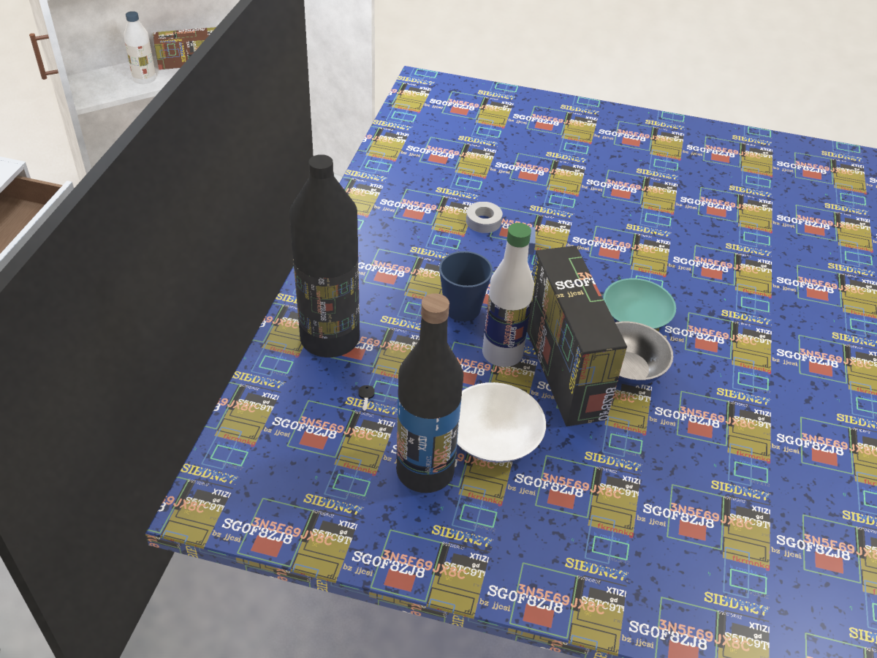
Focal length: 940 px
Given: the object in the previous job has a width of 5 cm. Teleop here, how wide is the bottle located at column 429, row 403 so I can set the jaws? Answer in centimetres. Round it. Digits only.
7

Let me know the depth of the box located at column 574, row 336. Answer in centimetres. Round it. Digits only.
120

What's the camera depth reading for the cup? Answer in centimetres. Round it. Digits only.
143

